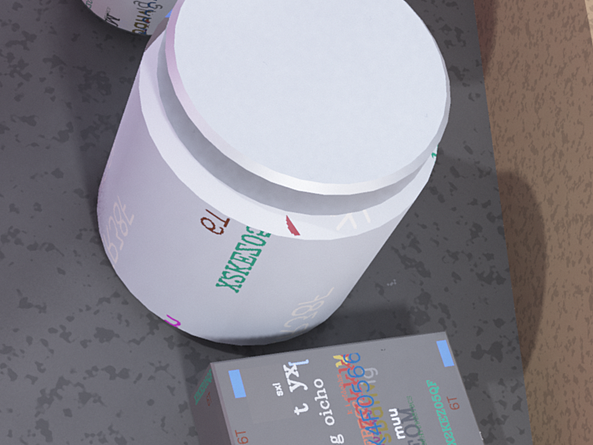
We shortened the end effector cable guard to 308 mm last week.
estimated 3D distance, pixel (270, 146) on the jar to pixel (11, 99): 131 mm
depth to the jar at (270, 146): 372 mm
